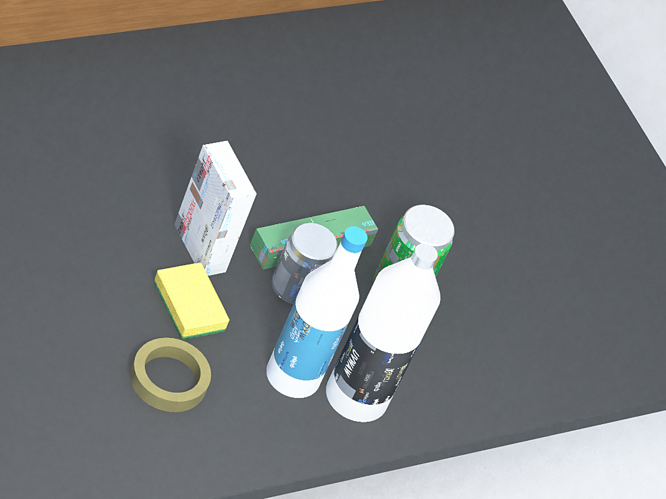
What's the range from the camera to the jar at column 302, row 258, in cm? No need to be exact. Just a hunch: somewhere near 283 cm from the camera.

about 335 cm

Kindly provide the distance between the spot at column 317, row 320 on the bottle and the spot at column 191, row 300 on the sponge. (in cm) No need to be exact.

about 22 cm

